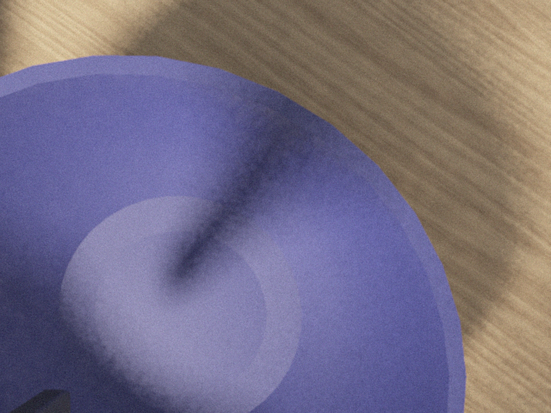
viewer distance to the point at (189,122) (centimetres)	10.1
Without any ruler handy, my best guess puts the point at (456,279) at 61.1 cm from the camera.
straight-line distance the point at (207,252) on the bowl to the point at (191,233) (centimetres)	0.7
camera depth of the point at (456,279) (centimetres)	13
